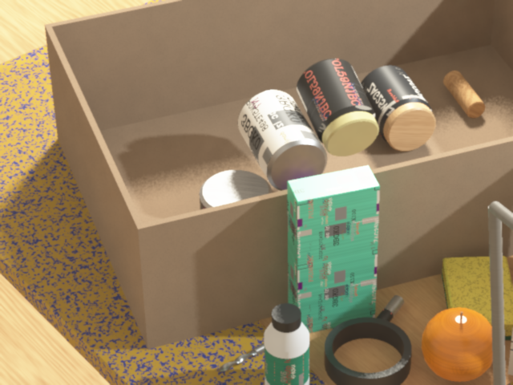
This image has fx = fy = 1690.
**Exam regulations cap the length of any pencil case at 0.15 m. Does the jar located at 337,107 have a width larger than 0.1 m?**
No

